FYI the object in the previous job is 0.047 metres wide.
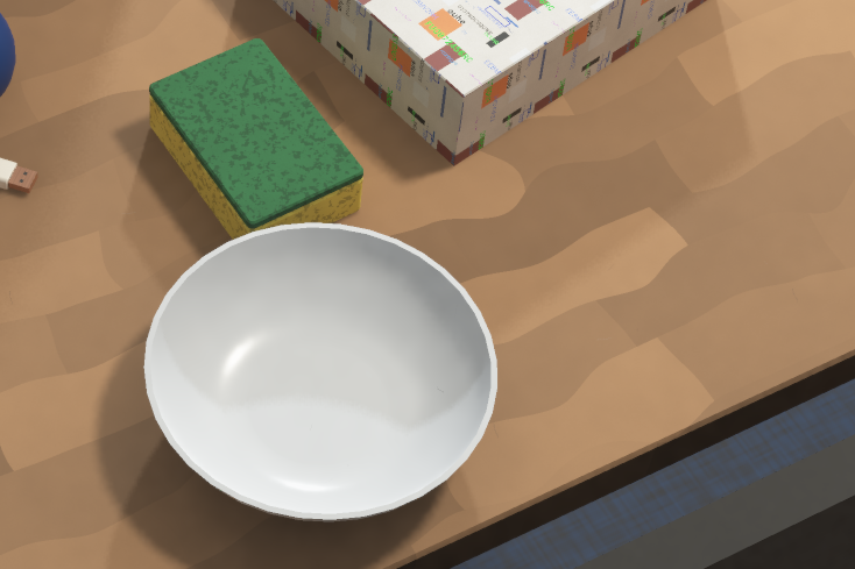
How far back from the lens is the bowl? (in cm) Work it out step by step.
True size ≈ 16.8 cm
Opposite edges: (144, 362), (497, 382)
Size in pixels = √((497 - 144)² + (382 - 362)²) = 354 px
Focal length ≈ 2480 px
Distance = focal length · true size / size in pixels = 2480 · 16.8 / 354 = 117.7 cm
